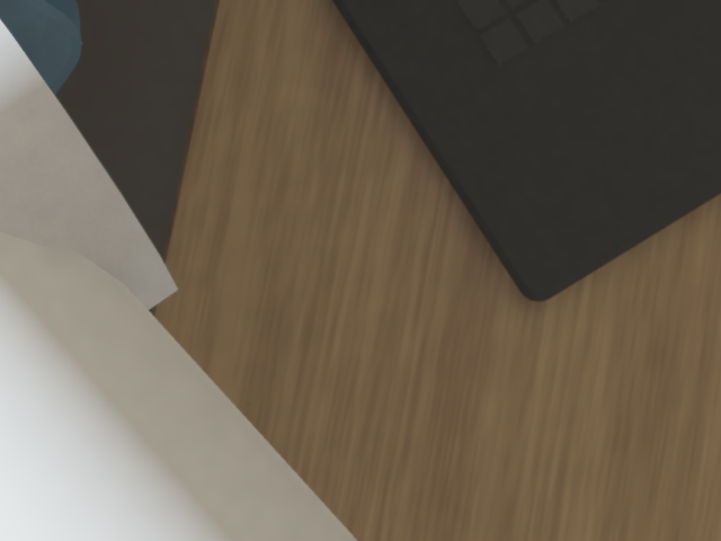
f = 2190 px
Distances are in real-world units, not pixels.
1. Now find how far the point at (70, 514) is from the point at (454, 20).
~64.7 cm
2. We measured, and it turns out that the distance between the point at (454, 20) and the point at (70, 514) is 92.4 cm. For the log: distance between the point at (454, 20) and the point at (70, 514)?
92.4 cm
